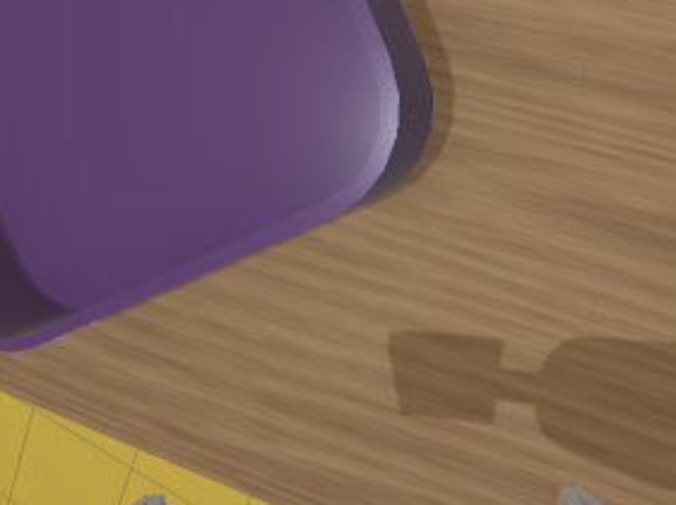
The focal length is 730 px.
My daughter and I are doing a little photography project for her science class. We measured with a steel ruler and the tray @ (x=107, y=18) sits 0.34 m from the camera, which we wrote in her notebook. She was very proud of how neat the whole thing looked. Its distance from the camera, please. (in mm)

340 mm

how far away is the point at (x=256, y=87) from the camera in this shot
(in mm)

321 mm

